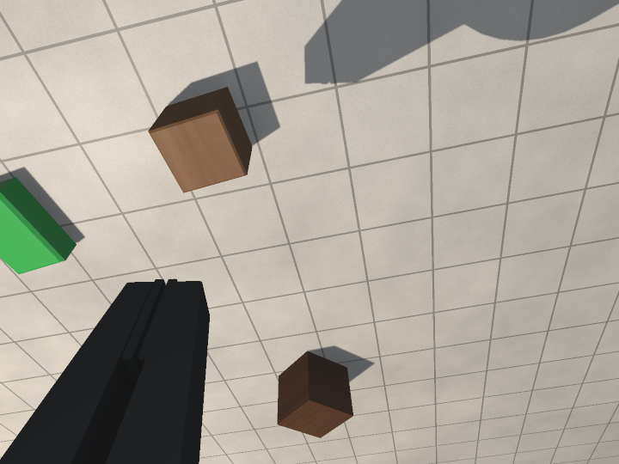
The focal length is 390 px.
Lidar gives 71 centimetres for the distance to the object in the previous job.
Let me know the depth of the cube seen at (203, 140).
14 centimetres
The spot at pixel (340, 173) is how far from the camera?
18 centimetres
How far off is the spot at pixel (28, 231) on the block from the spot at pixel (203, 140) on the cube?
10 centimetres
